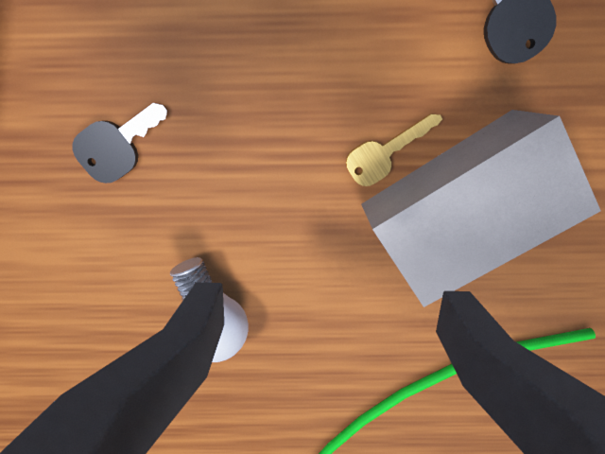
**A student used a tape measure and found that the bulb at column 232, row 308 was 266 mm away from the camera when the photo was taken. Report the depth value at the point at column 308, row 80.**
That's 240 mm.

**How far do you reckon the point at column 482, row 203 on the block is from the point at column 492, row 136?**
44 mm

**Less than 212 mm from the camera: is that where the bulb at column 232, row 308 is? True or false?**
False

